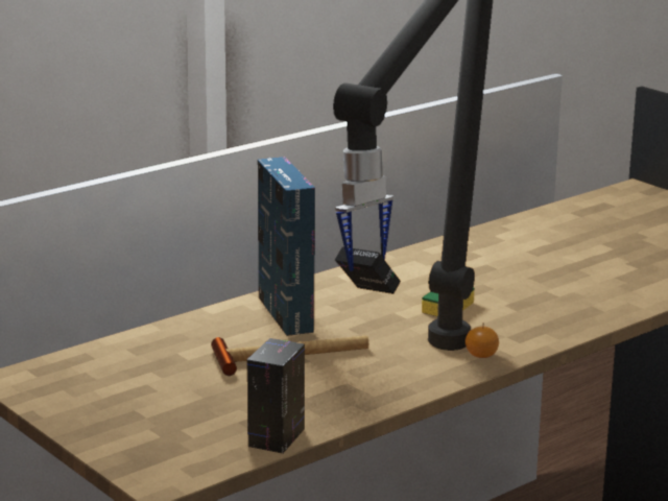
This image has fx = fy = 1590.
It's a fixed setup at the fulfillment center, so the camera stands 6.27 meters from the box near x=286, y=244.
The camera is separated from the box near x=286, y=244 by 6.27 meters.
